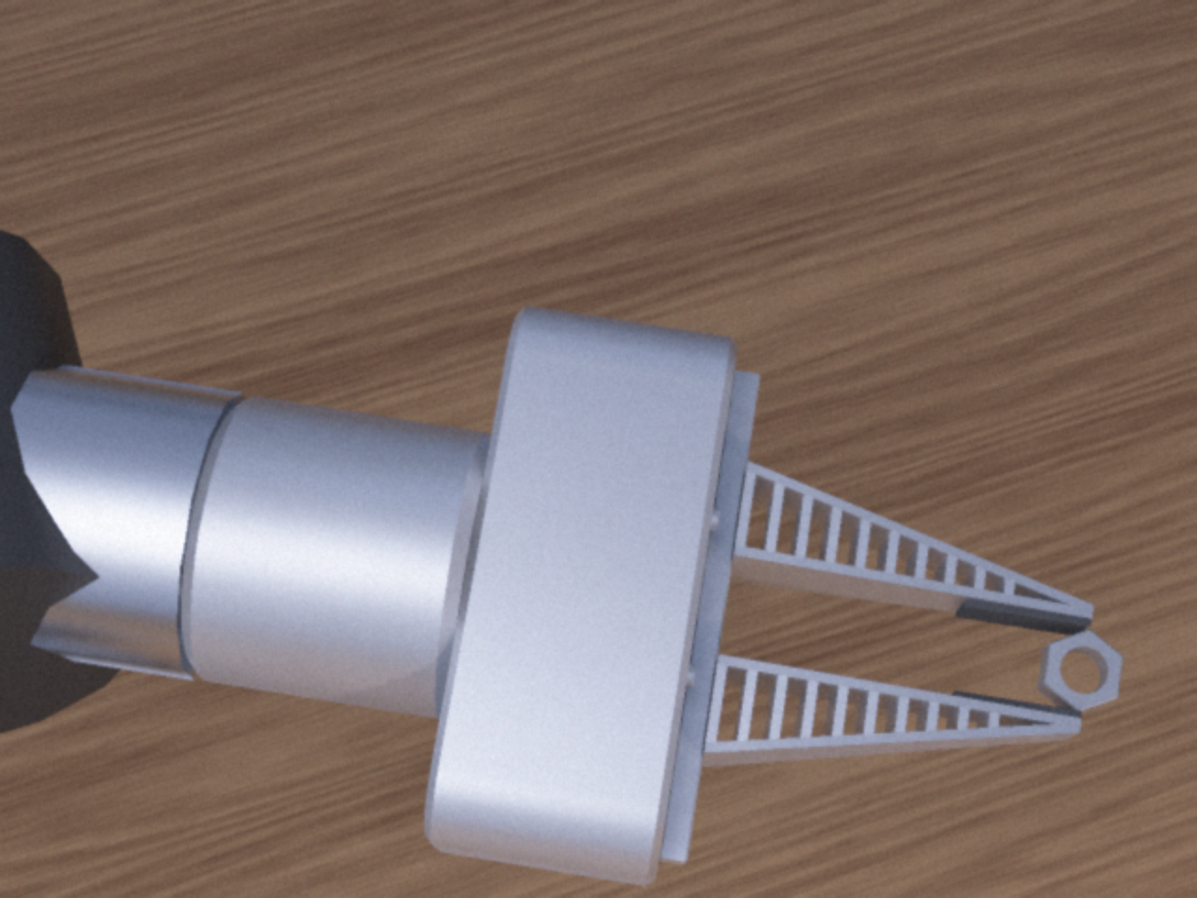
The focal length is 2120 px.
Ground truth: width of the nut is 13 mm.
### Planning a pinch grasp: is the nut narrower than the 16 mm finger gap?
Yes.

